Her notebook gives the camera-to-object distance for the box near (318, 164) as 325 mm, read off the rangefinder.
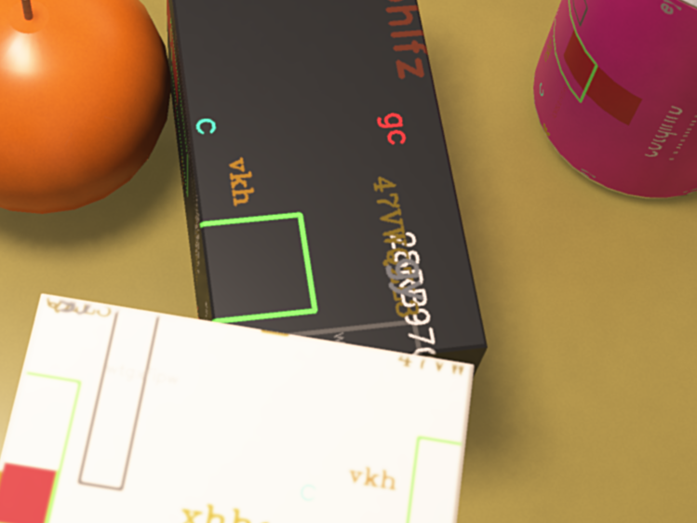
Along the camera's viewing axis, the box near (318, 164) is 325 mm out.
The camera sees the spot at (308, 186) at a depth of 323 mm.
